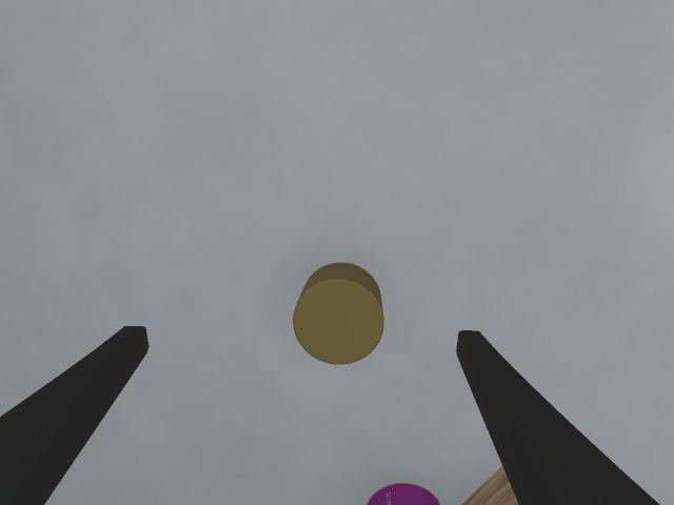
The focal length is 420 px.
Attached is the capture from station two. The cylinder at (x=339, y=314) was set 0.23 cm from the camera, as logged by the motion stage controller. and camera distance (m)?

I think there's been a mix-up: it looks like 0.225m, not 0.23 cm.

